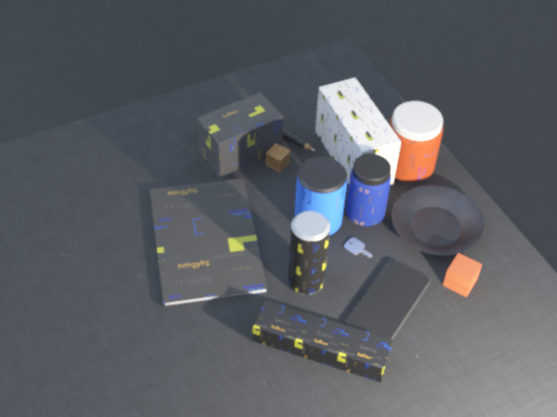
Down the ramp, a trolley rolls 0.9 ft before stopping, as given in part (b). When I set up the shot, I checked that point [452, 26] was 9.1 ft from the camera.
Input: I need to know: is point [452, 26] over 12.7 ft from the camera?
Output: Nope.
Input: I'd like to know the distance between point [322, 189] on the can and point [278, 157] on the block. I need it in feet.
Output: 0.6 ft.
